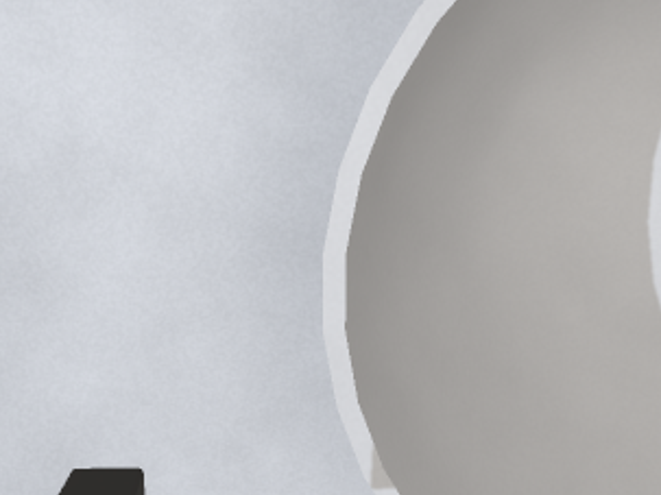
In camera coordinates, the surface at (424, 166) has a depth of 16 cm.
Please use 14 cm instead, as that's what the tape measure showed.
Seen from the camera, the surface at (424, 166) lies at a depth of 14 cm.
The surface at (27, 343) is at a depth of 17 cm.
